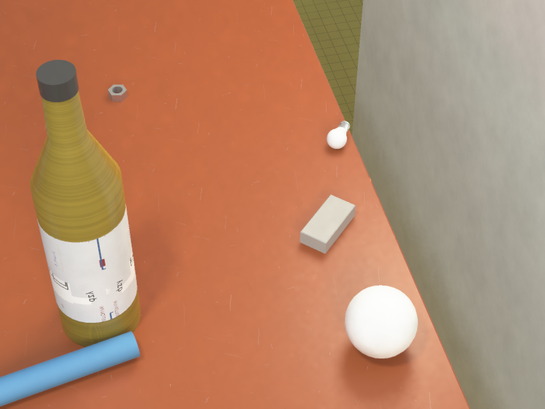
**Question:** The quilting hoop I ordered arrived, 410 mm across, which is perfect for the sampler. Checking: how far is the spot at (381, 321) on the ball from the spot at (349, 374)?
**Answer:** 67 mm

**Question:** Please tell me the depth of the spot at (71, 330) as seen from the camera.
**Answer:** 973 mm

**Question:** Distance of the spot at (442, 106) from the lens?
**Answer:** 1470 mm

